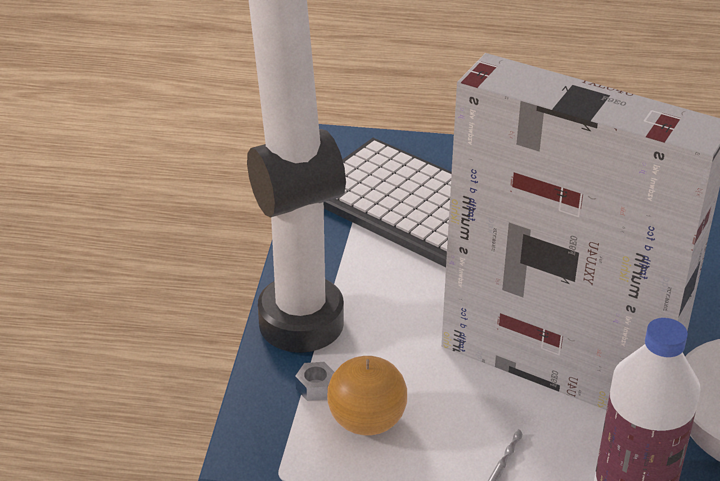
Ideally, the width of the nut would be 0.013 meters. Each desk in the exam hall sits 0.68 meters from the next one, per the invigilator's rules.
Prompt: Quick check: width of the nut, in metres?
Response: 0.031

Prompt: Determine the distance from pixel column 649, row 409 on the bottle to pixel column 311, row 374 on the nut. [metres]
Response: 0.332

